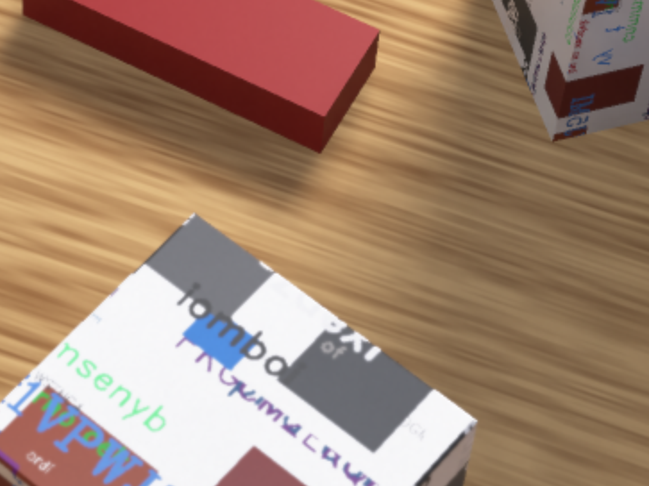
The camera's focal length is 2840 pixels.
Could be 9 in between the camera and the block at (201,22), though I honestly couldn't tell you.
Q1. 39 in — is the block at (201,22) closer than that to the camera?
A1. yes

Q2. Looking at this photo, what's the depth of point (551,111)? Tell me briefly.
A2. Relative to the camera, point (551,111) sits at a depth of 32 in.

